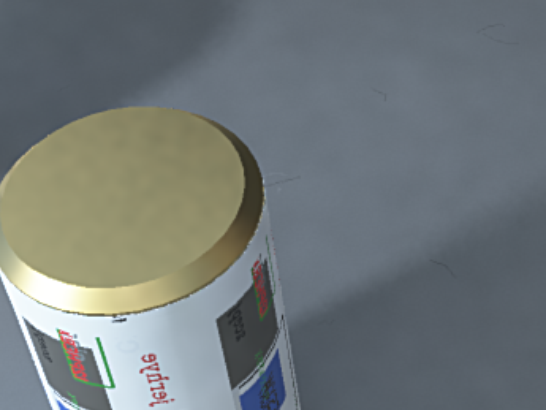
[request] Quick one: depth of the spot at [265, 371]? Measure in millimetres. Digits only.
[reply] 356
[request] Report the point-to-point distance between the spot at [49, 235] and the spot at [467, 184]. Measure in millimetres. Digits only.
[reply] 201
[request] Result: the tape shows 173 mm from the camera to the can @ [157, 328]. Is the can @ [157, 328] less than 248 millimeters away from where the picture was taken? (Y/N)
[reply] Y
